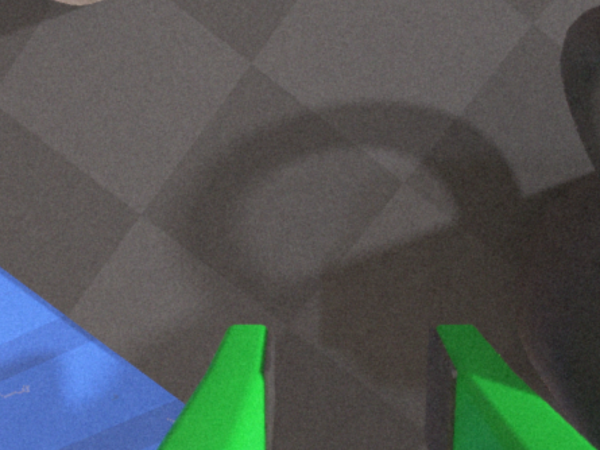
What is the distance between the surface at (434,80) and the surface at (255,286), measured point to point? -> 7cm
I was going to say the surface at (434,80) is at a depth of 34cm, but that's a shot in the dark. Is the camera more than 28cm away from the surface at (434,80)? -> nope
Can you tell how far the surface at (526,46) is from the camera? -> 18cm
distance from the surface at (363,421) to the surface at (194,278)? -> 6cm
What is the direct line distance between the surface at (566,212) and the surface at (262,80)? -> 8cm
